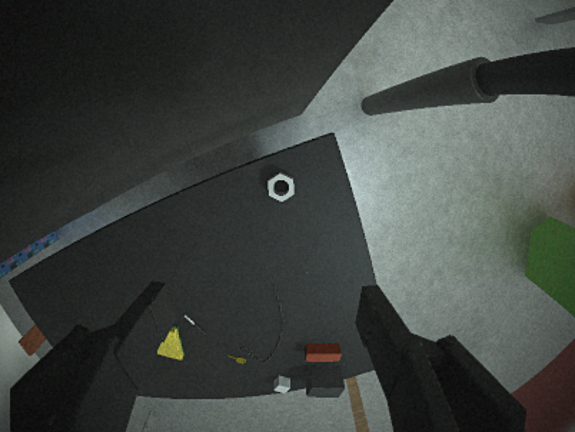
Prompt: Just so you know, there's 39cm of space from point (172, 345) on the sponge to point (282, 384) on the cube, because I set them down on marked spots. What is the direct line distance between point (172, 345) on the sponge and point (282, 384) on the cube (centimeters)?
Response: 39 cm

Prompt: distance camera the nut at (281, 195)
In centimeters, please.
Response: 51.7 cm

